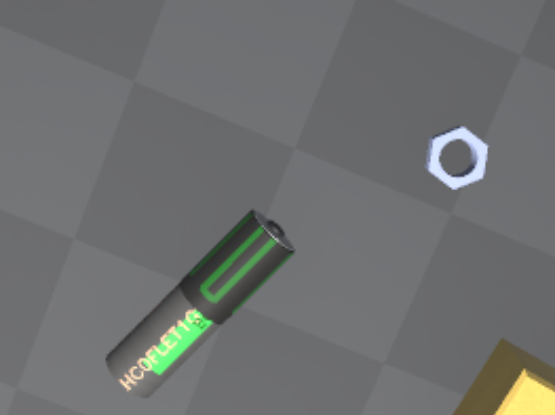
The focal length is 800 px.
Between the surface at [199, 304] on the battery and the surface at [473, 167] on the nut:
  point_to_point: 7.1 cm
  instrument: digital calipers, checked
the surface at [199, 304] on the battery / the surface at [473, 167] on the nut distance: 7.1 cm
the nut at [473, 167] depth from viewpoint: 18.4 cm
